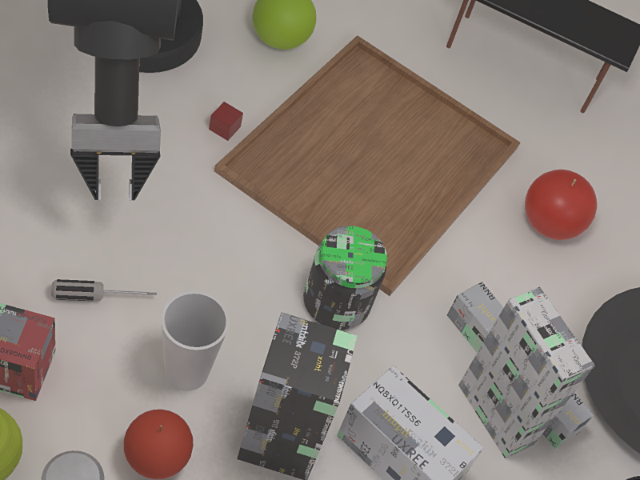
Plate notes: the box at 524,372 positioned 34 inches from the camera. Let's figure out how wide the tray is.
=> 7.6 inches
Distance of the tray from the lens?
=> Depth: 42.5 inches.
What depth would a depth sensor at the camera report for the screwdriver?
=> The camera is 36.8 inches from the screwdriver.
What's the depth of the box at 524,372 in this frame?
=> Using the given value, 34 inches.
